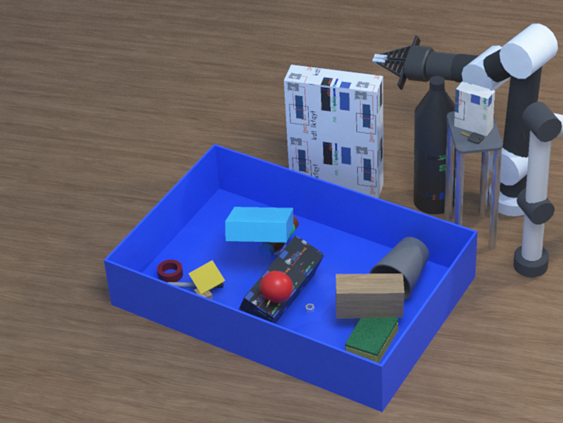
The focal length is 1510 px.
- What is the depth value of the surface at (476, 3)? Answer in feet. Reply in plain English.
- Its depth is about 12.2 ft.
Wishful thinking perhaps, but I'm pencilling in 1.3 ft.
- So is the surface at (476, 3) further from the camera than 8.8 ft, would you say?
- yes
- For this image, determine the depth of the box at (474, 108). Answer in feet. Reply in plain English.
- It's roughly 9.4 ft from the lens.
